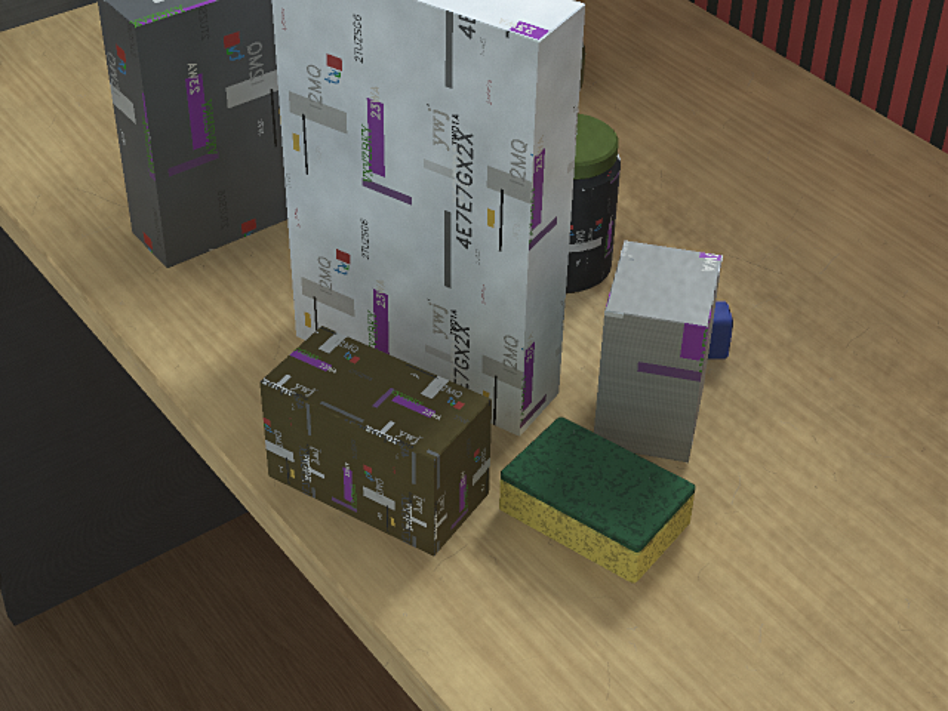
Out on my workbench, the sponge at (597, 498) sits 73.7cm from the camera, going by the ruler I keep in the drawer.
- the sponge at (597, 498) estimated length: 8.2cm
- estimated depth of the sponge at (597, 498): 73.7cm
